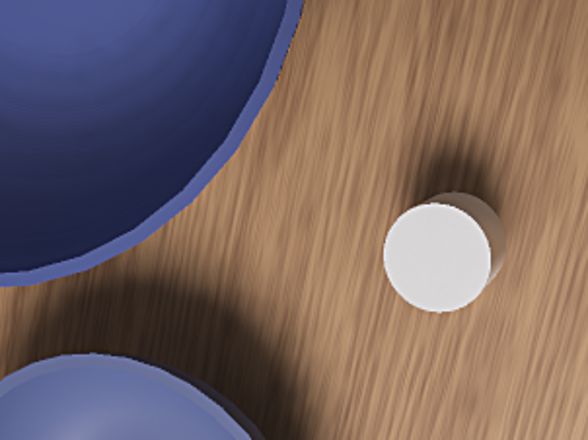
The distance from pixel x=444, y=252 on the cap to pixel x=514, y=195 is 2.4 cm.
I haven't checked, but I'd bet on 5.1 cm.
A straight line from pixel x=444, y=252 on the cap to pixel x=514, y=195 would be 2.4 cm long.
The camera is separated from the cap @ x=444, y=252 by 22.1 cm.
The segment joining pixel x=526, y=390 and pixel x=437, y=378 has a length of 2.1 cm.
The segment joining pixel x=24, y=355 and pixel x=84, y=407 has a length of 2.5 cm.
